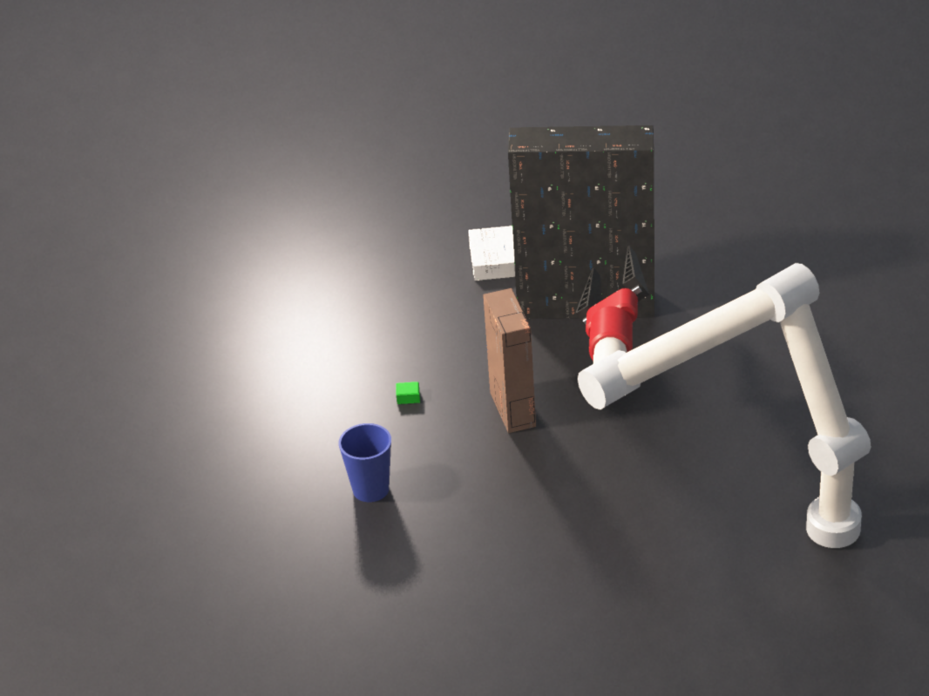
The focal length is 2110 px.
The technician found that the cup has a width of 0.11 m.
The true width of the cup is 0.11 m.
